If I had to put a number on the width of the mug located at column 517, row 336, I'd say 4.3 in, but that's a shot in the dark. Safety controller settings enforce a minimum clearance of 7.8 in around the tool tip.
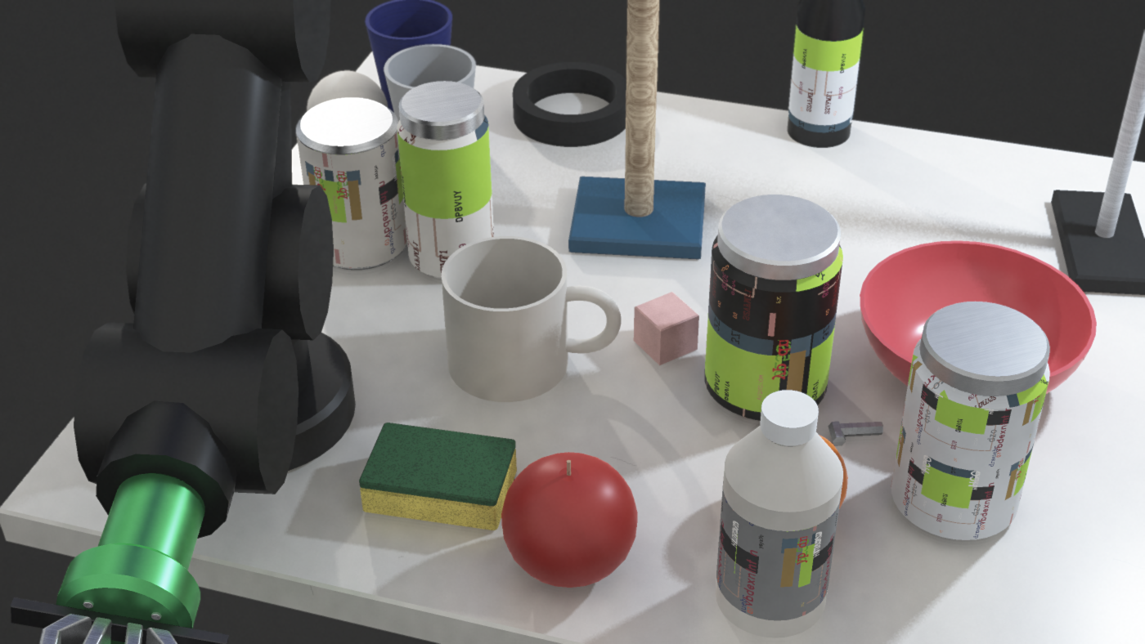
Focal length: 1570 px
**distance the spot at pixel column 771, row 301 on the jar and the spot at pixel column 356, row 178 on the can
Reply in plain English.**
The Euclidean distance from the spot at pixel column 771, row 301 on the jar to the spot at pixel column 356, row 178 on the can measures 12.9 in.

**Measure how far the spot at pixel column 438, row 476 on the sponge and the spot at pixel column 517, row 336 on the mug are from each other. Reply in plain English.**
The Euclidean distance from the spot at pixel column 438, row 476 on the sponge to the spot at pixel column 517, row 336 on the mug measures 4.5 in.

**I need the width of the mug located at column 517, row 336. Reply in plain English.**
The span of the mug located at column 517, row 336 from edge to edge is 4.5 in.

